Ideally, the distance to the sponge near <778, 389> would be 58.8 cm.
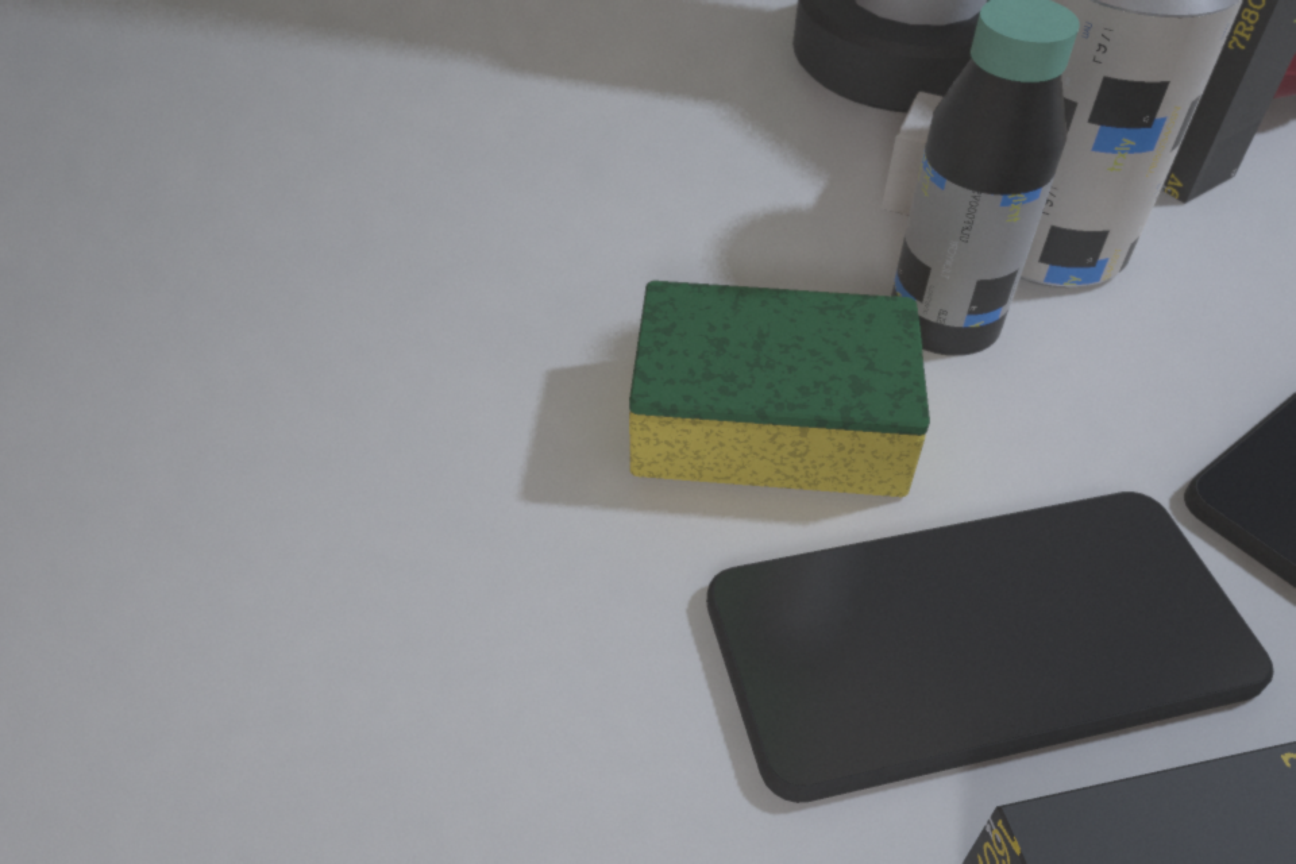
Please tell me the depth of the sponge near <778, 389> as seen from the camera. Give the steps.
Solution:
Real size ≈ 9.4 cm
Edges: (633, 376), (927, 399)
Apparent size = √((927 − 633)² + (399 − 376)²) = 295 px
Focal length ≈ 1080 px
Depth = focal length × real size ÷ apparent size = 1080 × 9.4 ÷ 295 = 34.4 cm
